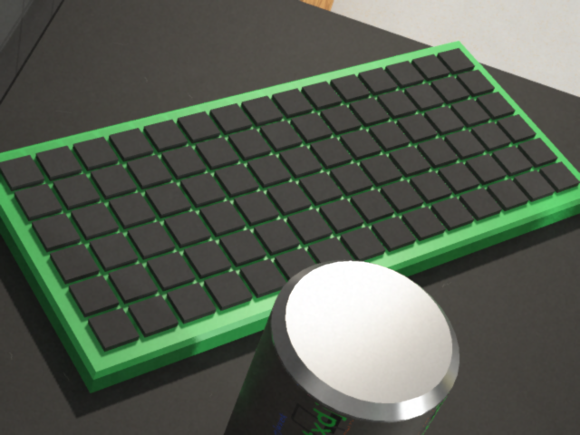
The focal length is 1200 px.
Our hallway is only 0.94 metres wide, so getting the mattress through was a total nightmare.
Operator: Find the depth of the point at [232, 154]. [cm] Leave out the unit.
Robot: 59.1
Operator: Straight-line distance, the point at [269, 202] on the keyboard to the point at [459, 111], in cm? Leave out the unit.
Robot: 14
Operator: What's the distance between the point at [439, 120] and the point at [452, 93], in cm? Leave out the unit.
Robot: 2.6
